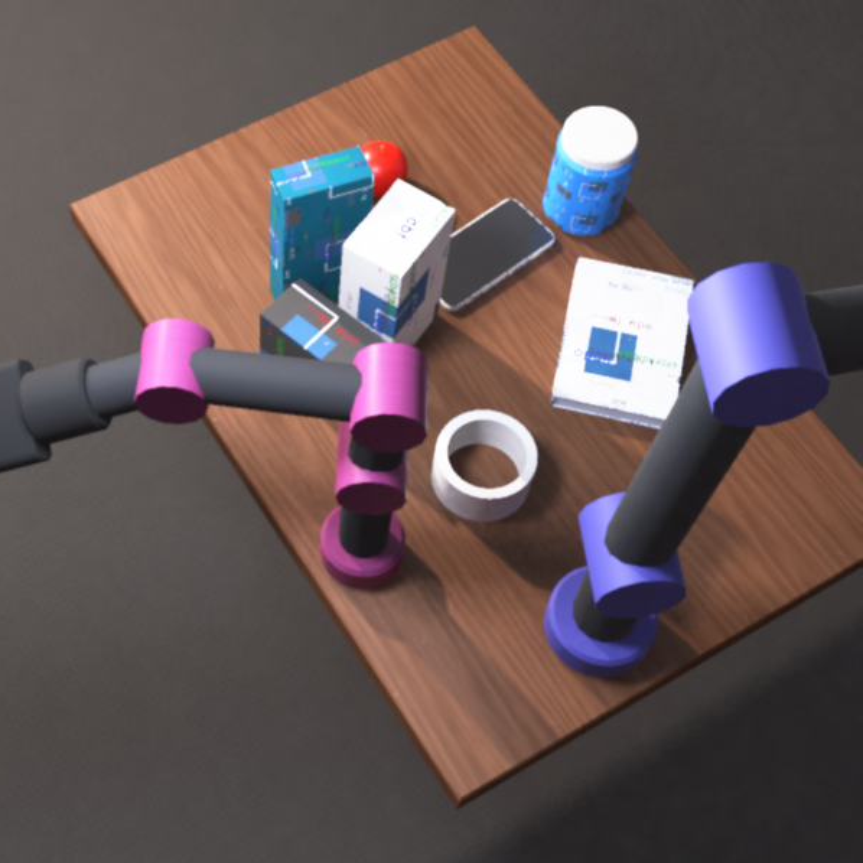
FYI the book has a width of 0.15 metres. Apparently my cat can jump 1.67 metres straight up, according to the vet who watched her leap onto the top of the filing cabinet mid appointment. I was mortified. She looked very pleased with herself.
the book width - 0.15 metres
